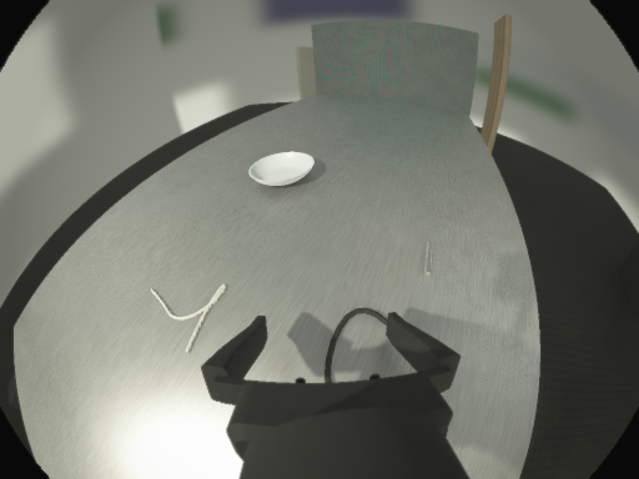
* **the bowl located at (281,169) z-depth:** 41 cm
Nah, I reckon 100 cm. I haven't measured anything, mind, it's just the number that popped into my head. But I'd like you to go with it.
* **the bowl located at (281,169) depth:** 41 cm
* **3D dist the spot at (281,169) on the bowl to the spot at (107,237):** 41 cm
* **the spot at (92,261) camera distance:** 28 cm
